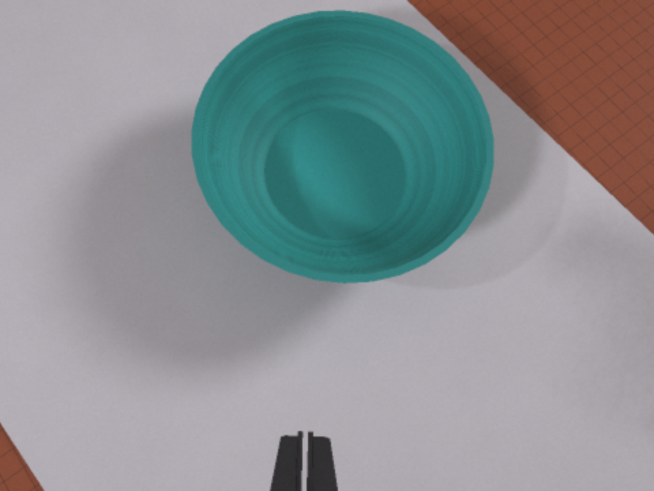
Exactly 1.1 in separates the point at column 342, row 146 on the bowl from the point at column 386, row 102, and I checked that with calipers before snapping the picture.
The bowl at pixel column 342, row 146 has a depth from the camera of 10.7 in.
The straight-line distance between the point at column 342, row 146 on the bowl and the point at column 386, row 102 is 1.1 in.
